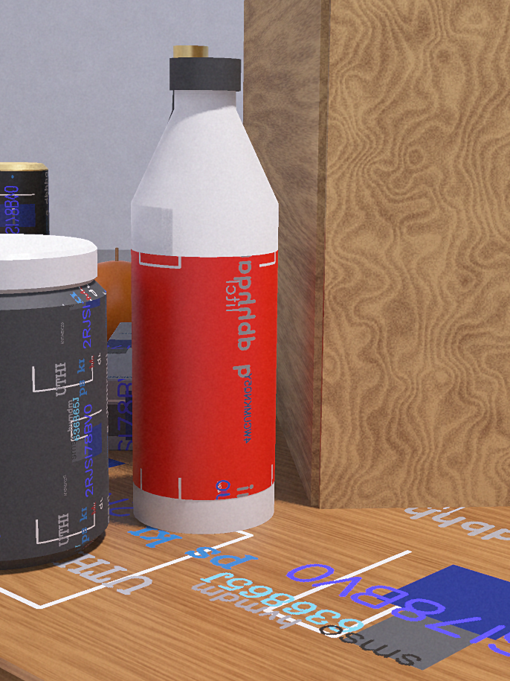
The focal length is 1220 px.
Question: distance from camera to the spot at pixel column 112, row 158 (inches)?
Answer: About 173.3 inches.

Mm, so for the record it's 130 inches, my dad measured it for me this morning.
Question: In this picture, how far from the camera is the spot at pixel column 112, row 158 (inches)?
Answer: 130 inches.

